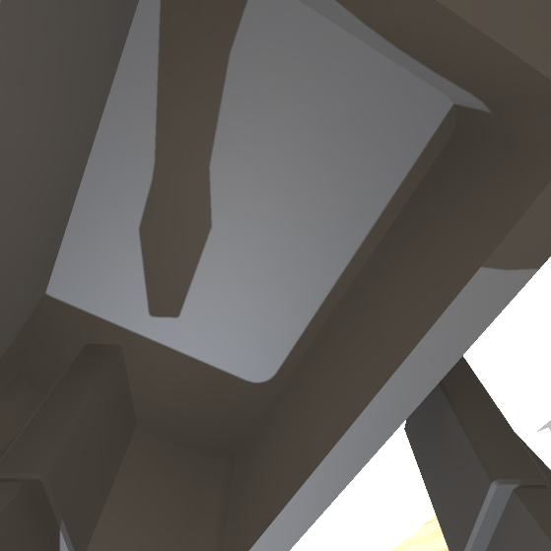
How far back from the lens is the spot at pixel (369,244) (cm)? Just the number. 9.3
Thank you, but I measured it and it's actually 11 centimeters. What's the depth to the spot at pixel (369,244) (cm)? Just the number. 11
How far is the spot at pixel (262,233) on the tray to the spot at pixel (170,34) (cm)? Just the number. 5.2
